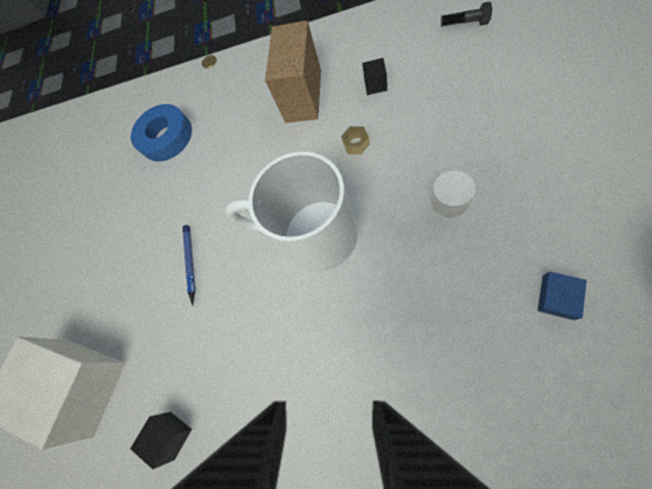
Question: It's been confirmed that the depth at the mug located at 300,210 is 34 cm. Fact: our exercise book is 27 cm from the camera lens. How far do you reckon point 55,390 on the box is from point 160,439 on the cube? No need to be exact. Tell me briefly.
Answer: 10 cm

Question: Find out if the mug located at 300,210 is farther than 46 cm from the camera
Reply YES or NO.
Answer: NO

